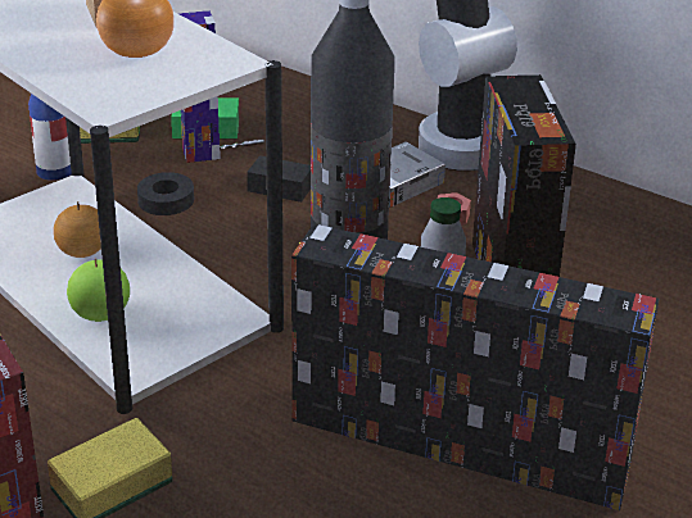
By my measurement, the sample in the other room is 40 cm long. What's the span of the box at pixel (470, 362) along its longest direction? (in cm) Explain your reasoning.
Depth ≈ 106.6 cm
Edge pixels: (291, 329), (639, 404)
Size in pixels = √((639 − 291)² + (404 − 329)²) = 356 px
Focal length ≈ 1260 px
True size = depth × size in pixels ÷ focal length = 106.6 × 356 ÷ 1260 = 30.1 cm
